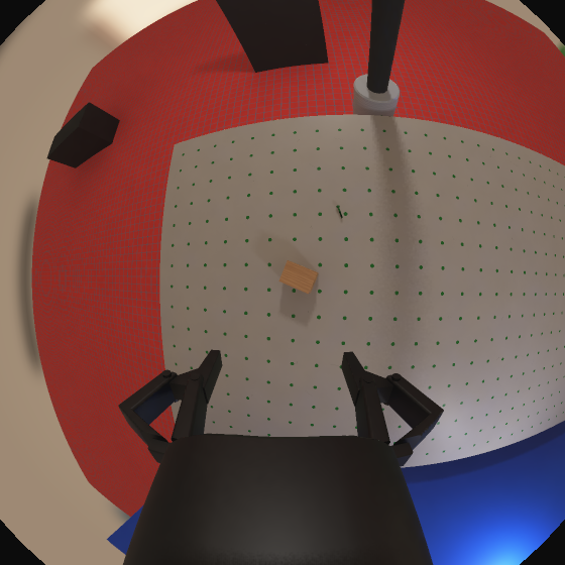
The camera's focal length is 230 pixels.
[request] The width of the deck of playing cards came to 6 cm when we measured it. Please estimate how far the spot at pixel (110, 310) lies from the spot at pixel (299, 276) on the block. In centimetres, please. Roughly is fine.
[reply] Around 187 cm
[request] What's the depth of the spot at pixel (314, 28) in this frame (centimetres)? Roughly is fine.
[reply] Around 75 cm
